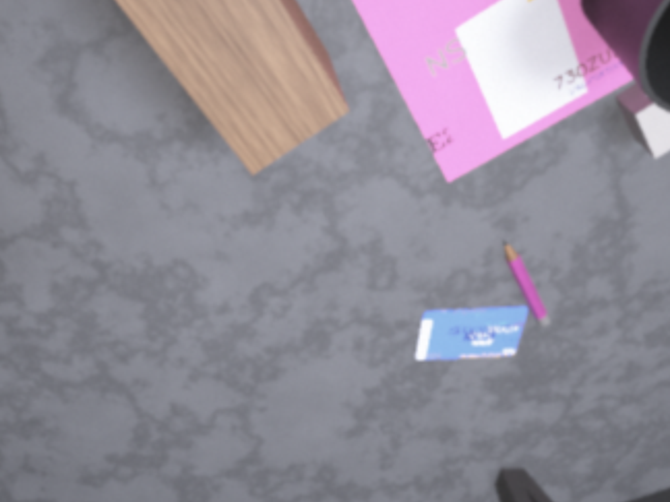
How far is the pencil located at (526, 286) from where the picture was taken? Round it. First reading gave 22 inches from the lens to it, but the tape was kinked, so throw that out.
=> ~21 inches
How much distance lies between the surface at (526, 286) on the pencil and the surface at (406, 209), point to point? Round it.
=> ~5 inches
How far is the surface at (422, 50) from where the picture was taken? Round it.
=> ~17 inches
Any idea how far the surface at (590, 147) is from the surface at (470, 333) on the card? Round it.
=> ~7 inches
